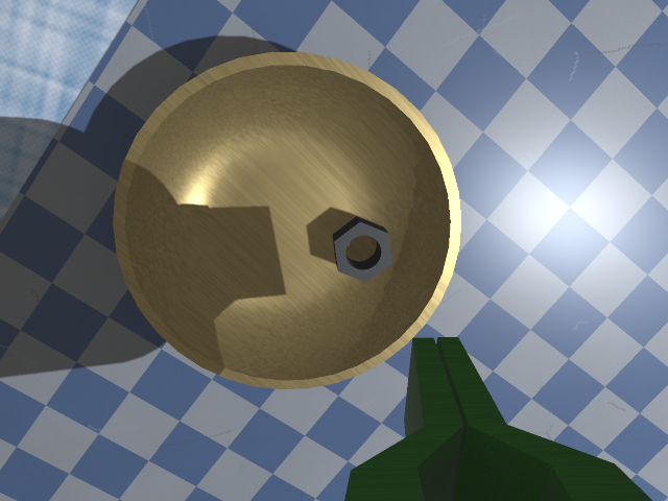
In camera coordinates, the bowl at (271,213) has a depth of 14.8 centimetres.
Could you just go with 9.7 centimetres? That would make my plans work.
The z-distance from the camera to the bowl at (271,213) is 14.8 centimetres.
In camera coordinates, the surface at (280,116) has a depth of 13.8 centimetres.
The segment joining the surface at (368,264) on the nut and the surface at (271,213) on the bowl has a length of 3.3 centimetres.
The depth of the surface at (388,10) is 13.9 centimetres.
